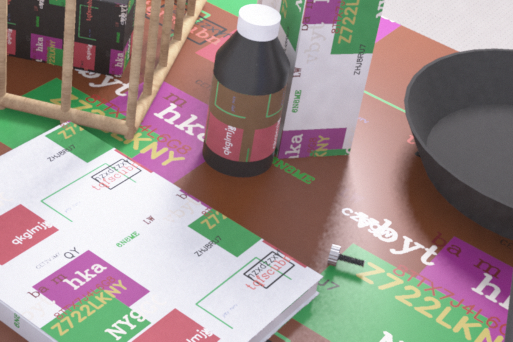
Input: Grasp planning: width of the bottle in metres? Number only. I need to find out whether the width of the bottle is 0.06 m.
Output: 0.054
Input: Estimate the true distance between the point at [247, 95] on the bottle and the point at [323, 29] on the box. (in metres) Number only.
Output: 0.074
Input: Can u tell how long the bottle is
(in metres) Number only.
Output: 0.132
